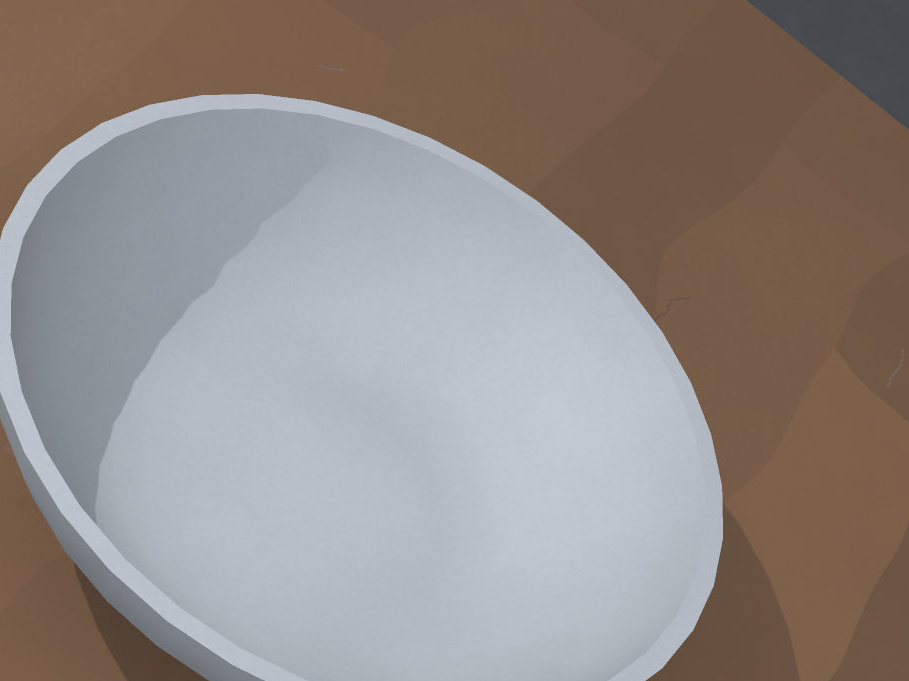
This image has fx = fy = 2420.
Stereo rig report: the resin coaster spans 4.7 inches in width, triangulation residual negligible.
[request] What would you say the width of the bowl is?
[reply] Approx. 4.3 inches
